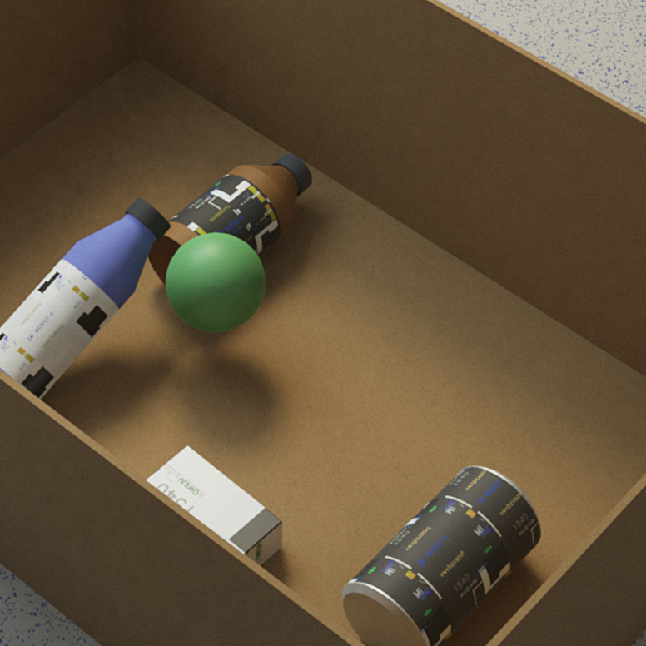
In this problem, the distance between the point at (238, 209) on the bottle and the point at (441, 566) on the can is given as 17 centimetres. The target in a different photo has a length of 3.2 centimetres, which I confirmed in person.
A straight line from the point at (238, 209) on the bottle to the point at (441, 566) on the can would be 17 centimetres long.
